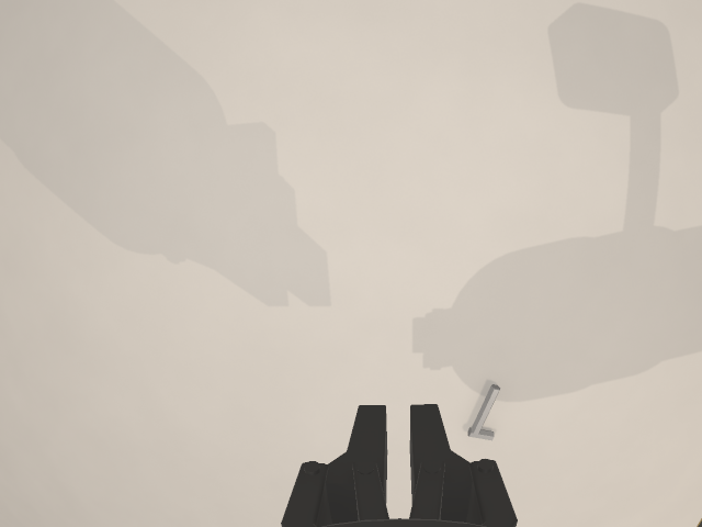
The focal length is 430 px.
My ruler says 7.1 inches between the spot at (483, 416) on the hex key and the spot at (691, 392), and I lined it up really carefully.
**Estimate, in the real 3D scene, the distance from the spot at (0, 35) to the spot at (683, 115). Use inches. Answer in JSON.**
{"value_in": 19.4}

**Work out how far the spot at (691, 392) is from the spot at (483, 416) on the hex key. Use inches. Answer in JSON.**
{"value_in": 7.1}

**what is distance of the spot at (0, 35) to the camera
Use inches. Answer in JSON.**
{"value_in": 8.8}

